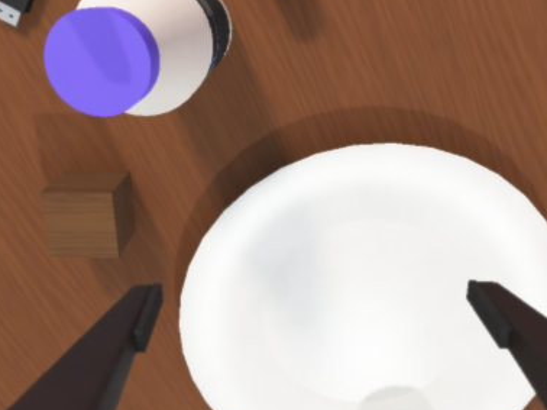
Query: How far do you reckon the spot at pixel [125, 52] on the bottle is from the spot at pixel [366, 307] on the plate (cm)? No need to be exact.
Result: 26
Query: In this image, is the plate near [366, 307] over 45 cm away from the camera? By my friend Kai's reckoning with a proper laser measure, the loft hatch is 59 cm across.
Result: No.
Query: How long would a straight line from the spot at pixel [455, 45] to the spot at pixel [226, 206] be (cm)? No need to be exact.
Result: 16
